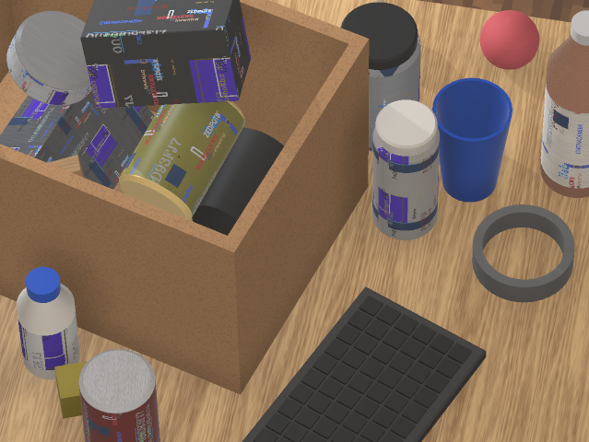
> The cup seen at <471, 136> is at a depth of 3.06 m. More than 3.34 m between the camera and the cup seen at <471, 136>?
No
